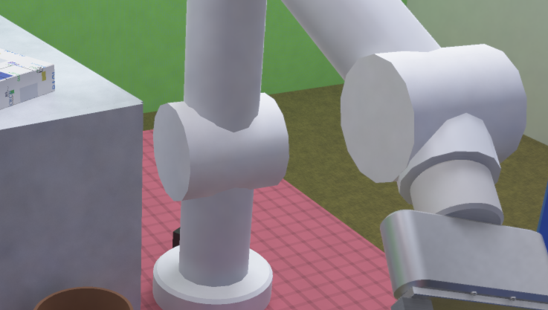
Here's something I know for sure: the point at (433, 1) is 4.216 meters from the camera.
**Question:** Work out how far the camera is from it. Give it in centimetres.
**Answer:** 421.6 centimeters.

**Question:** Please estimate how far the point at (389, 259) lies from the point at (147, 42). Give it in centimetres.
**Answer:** 315.5 centimeters

